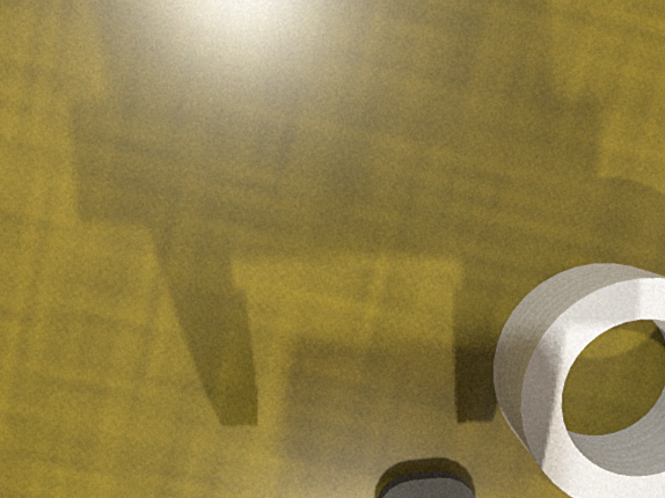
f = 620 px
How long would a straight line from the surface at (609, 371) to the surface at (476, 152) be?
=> 58mm
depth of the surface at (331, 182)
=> 132mm
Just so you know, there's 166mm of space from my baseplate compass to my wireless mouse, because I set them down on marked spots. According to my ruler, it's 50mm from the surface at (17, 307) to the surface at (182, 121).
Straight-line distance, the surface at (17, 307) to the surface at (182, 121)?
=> 50mm
